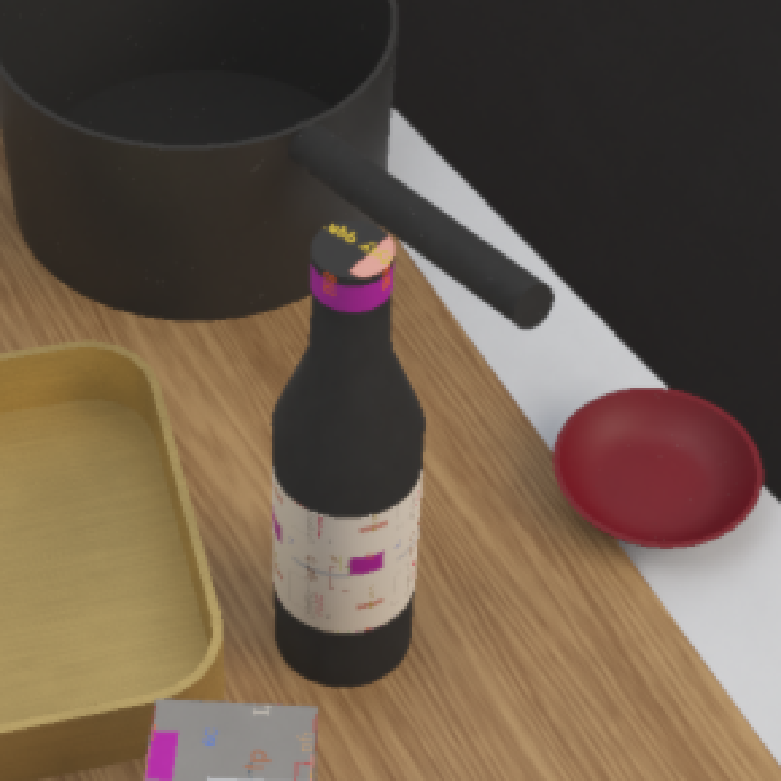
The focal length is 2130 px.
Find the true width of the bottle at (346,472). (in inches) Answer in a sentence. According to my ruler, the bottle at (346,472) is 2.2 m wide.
That 2.2 m doesn't fit this picture. I'd estimate 2.2 in.

